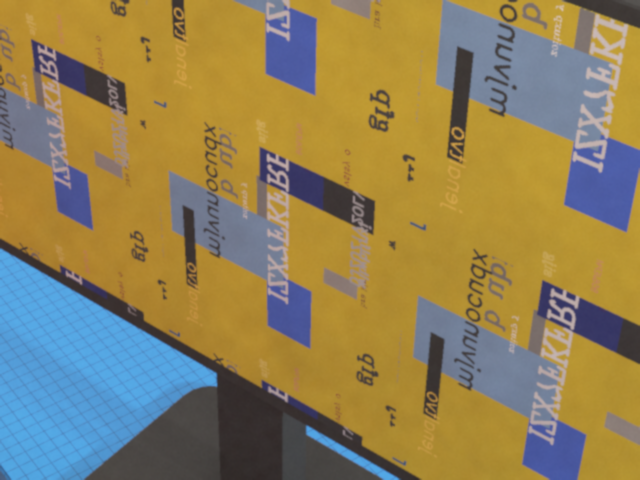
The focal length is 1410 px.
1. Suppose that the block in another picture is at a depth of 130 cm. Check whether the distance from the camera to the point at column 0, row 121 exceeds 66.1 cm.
Yes
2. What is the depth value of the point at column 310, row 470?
I'd say 100.2 cm.
